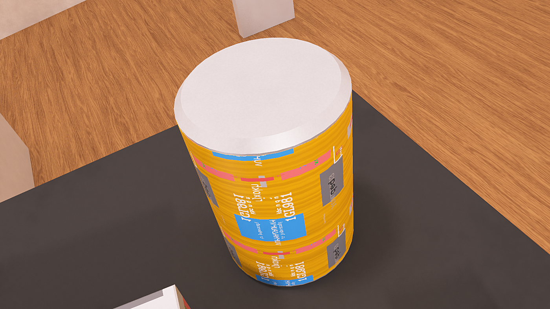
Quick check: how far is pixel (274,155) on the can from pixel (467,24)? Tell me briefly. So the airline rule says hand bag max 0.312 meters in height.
~2.158 meters
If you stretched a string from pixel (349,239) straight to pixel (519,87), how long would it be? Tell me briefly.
1.73 meters
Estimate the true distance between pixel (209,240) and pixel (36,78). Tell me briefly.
Looks like 2.335 meters.
